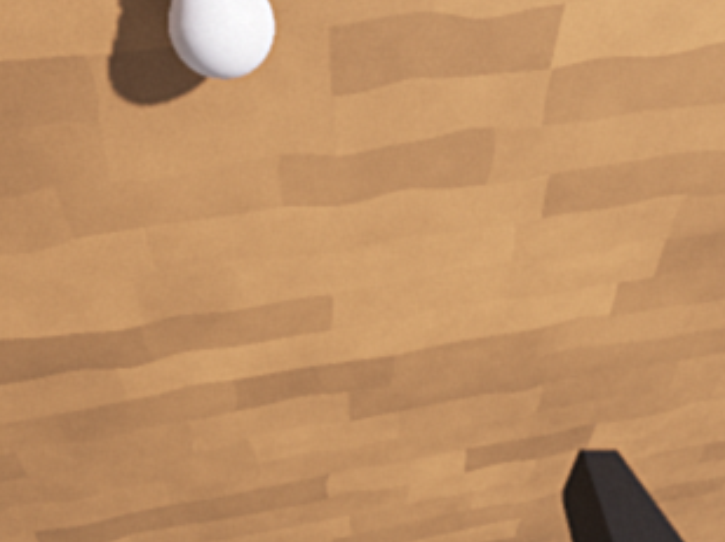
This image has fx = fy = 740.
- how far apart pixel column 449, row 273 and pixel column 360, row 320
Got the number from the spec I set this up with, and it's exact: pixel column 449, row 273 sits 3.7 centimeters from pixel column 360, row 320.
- 3.7 centimeters.
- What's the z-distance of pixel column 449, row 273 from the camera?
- 26.9 centimeters.
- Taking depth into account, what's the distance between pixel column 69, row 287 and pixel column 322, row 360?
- 9.8 centimeters.
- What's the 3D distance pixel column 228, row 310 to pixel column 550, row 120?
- 12.3 centimeters.
